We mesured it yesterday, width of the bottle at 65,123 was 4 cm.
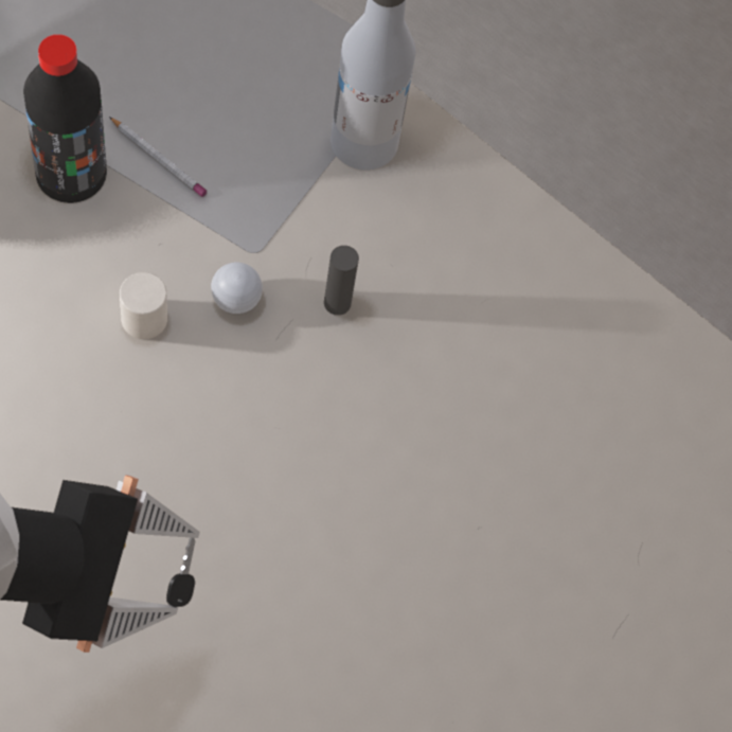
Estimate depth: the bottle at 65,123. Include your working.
Physical size ~ 4.0 cm, as given
Opposite edges: (28, 121), (102, 115)
Apparent size = sqrt((102 - 28)**2 + (121 - 115)**2) = 74 px
Focal length ~ 1820 px
Distance = focal length * physical size / apparent size = 1820 * 4.0 / 74 = 98.4 cm
